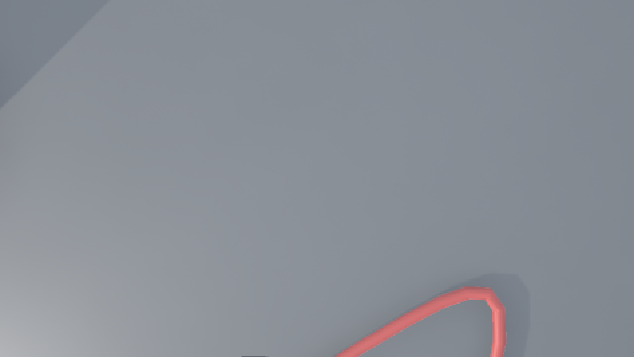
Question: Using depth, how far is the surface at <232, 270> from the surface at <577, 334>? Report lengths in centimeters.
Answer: 15.9 centimeters

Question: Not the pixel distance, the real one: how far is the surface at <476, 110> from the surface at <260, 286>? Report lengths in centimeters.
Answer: 12.4 centimeters

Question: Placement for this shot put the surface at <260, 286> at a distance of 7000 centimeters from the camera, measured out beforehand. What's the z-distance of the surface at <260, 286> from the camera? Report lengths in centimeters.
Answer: I think there's been a mix-up: it looks like 25.8 centimeters, not 7000 centimeters.

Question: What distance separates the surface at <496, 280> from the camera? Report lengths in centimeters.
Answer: 25.2 centimeters

